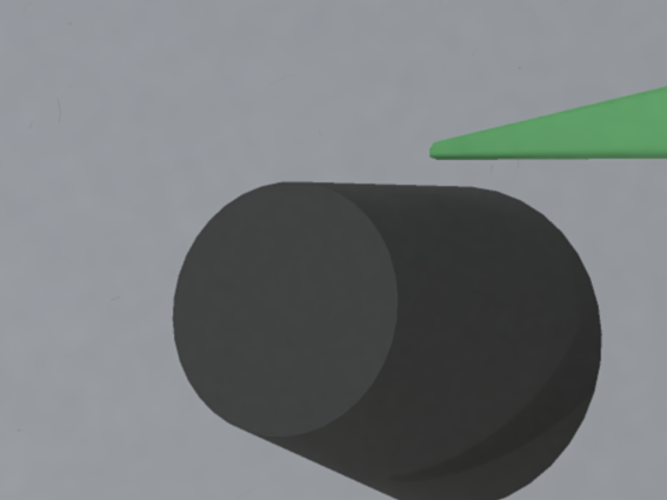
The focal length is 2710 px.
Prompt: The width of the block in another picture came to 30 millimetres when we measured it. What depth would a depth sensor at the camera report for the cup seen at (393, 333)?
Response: Looks like 644 millimetres.

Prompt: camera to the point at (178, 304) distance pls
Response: Roughly 673 millimetres.

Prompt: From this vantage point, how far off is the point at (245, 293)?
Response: Estimated at 664 millimetres.

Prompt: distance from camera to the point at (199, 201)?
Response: It's about 2017 millimetres away.

